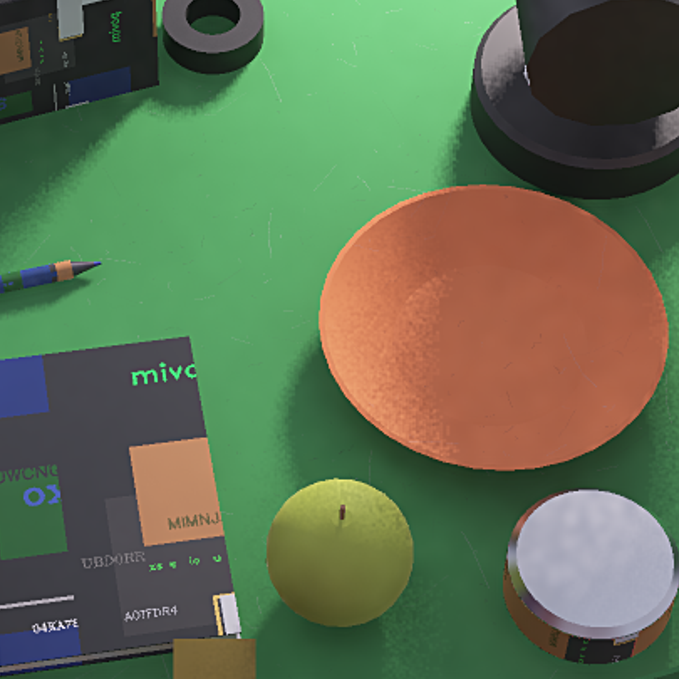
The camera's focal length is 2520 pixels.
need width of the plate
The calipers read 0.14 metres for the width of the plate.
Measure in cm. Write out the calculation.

Physical span = 14.0 cm (given)
So the width is 14.0 cm.
